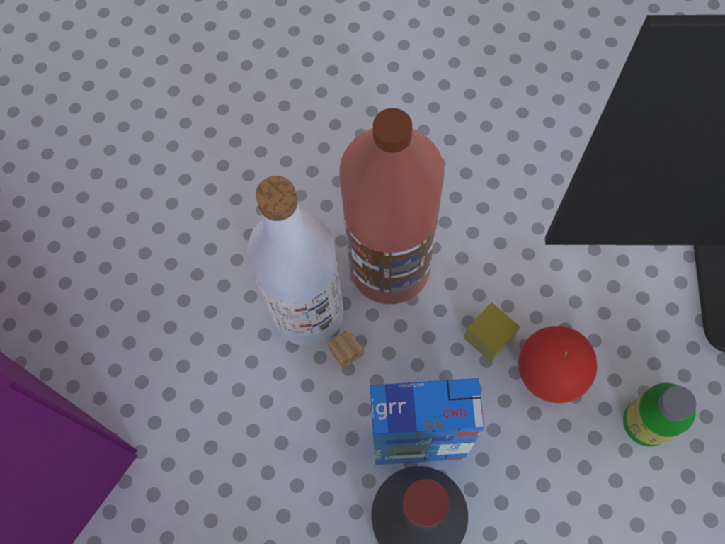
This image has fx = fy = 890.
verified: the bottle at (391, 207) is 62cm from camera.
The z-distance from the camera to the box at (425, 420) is 62cm.
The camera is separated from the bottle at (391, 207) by 62cm.
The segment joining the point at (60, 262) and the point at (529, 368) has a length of 44cm.
